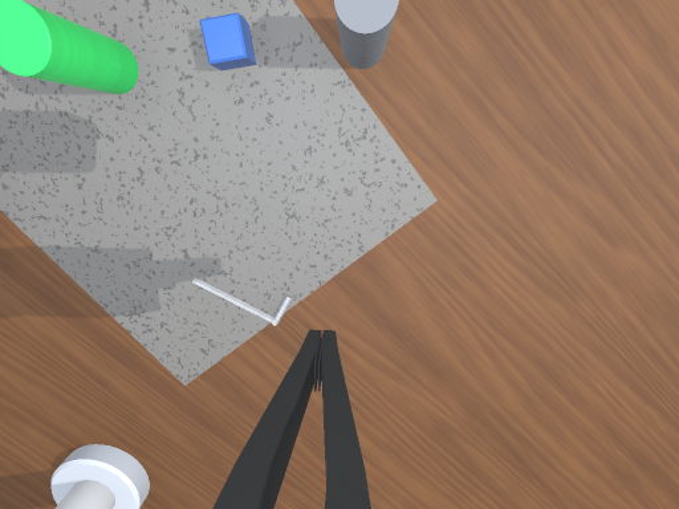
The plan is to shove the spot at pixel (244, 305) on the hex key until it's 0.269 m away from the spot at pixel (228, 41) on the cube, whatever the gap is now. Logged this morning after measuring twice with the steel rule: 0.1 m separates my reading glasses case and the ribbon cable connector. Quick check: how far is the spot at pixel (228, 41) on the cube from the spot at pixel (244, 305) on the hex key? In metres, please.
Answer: roughly 0.192 m
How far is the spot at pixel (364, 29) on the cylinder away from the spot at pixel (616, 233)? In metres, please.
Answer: I'd say 0.244 m.
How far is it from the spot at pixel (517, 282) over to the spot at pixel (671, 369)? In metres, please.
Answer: I'd say 0.16 m.
